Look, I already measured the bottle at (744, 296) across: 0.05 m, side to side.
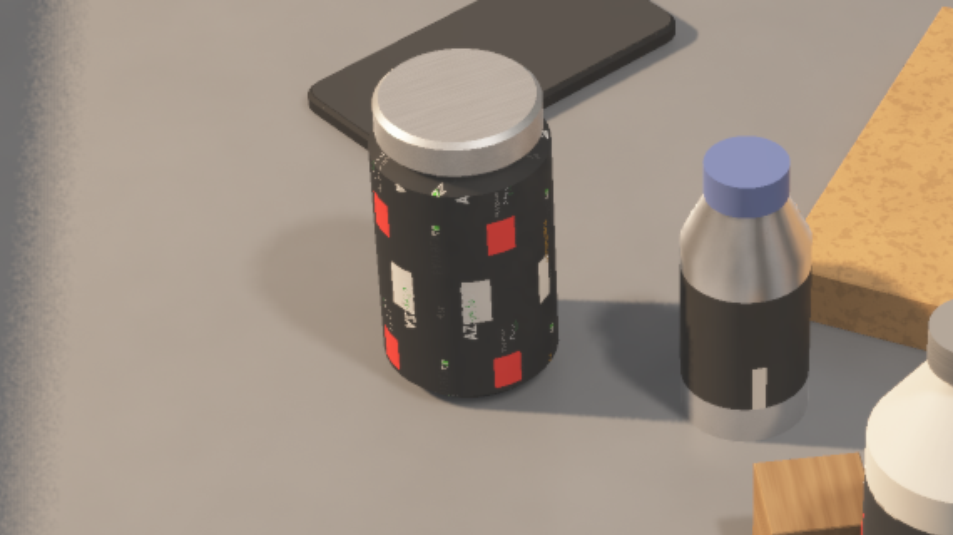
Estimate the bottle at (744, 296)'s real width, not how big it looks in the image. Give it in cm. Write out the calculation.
Physical span = 5.0 cm (from the question)
There's nothing to calculate: the width is 5.0 cm.
